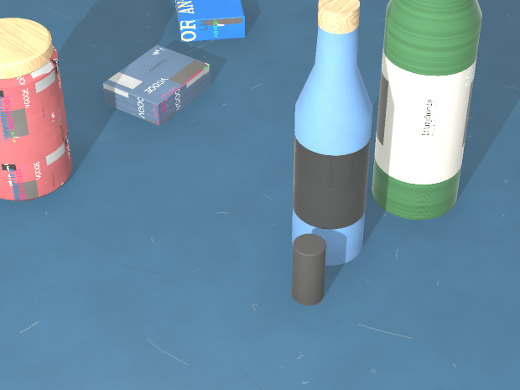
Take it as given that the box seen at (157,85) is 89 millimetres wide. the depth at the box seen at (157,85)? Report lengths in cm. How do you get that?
Physical size ≈ 8.9 cm (as stated)
Endpoints: (123, 110), (190, 57)
Size in the image = √((190 - 123)² + (110 - 57)²) = 85 px
Focal length ≈ 1080 px
Distance from the camera = focal length × physical size / size in the image = 1080 × 8.9 / 85 = 113.1 cm
